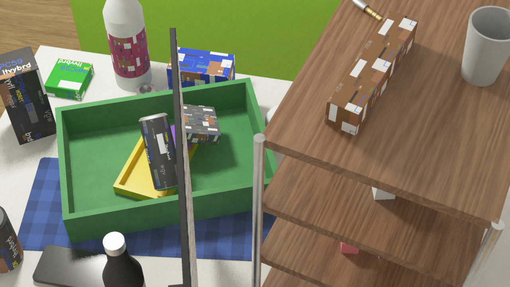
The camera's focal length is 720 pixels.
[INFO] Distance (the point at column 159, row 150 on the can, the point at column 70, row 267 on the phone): 0.25 meters
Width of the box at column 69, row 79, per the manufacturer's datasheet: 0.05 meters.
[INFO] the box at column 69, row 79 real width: 0.05 meters
